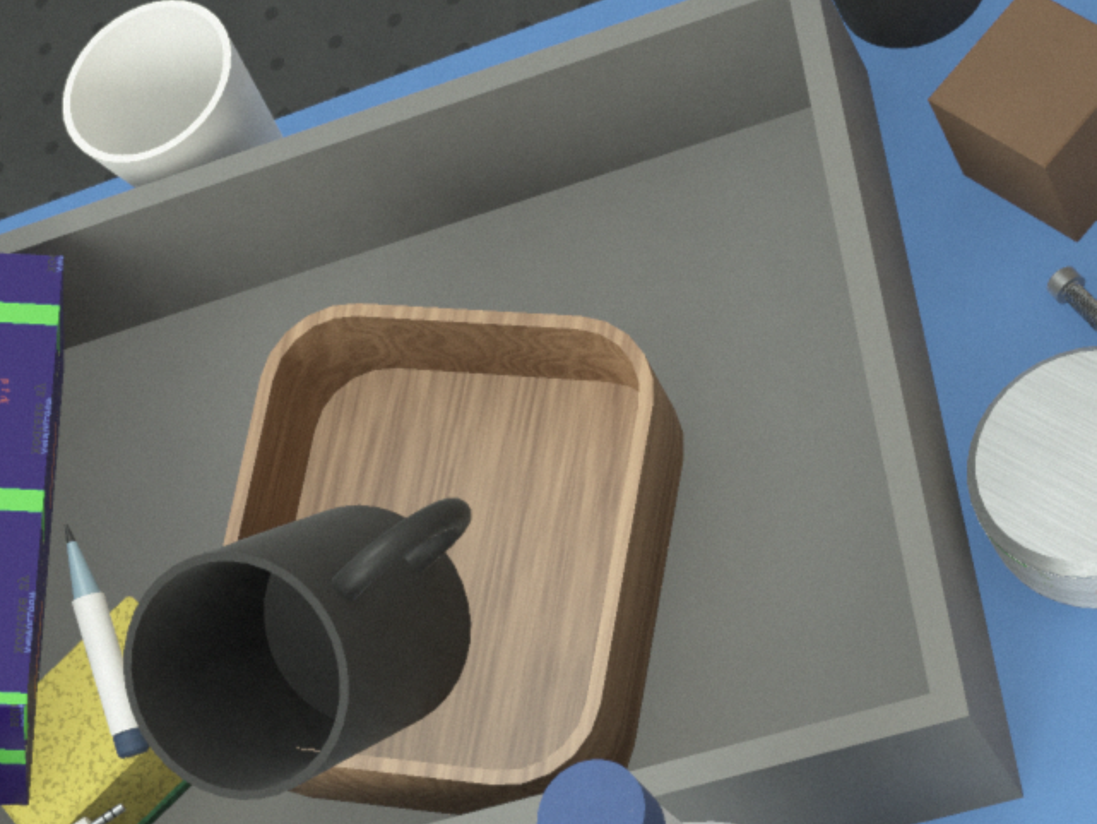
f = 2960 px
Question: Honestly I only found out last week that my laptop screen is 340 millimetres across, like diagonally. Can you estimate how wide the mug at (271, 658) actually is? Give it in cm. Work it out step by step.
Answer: Distance: about 95.7 cm
Edge pixels: (273, 530), (352, 756)
Size in the image = sqrt((352 - 273)^2 + (756 - 530)^2) = 239 px
Actual size = distance * size in the image / focal length = 95.7 * 239 / 2960 = 7.7 cm
